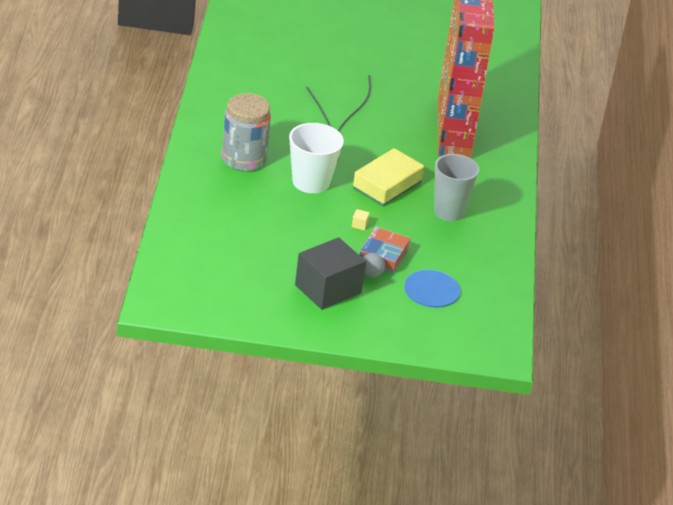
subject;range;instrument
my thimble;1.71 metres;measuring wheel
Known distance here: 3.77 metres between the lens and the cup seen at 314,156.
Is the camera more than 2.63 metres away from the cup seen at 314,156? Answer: Yes
